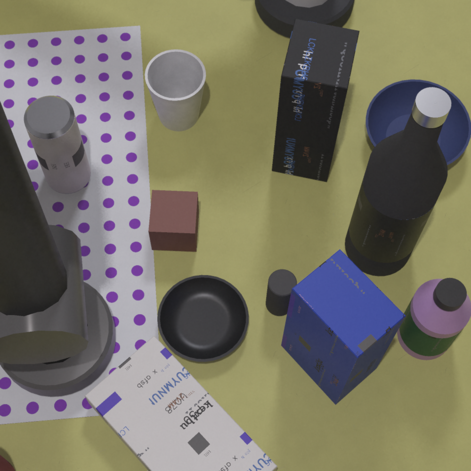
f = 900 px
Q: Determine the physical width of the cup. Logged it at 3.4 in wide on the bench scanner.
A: 3.4 in.
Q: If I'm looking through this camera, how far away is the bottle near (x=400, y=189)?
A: 43.6 in.
